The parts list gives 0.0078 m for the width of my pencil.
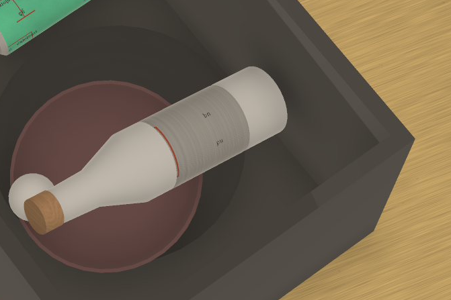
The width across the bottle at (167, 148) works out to 0.06 m.
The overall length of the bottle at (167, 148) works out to 0.24 m.
